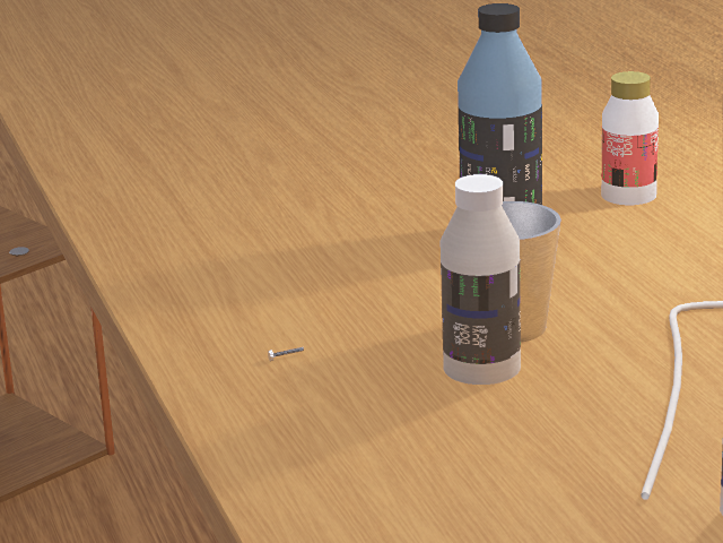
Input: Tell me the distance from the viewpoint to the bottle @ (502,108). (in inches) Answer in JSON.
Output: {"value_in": 54.4}
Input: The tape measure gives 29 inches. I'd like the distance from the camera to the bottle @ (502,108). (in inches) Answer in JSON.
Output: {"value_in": 29}
